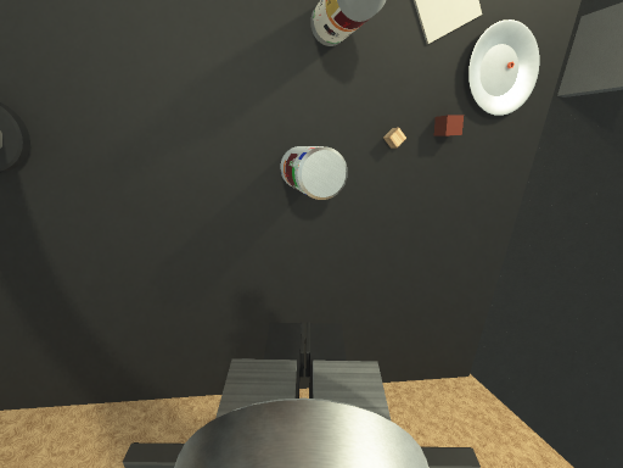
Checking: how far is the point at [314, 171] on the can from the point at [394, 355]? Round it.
Around 18 inches.

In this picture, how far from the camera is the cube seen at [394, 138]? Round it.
Estimated at 21 inches.

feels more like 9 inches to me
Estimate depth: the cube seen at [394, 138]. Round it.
The depth is 21 inches.

